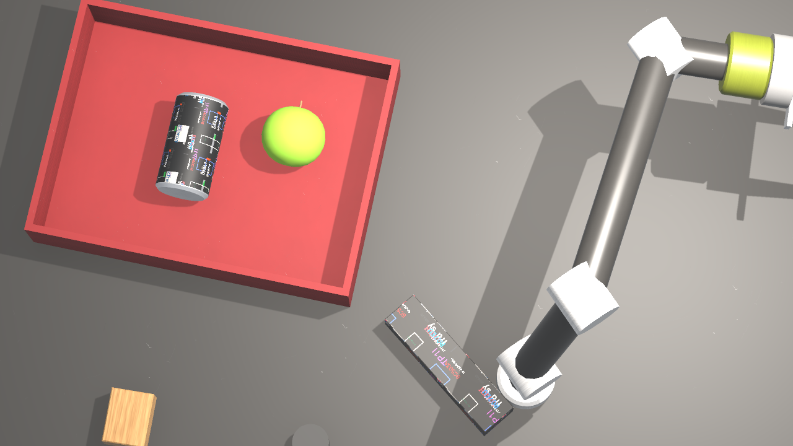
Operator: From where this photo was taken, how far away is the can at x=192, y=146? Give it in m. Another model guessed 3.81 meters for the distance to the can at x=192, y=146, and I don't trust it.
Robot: 2.94 meters.
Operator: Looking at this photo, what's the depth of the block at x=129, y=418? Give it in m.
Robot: 2.91 meters.
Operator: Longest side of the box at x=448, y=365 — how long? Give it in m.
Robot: 0.18 meters.
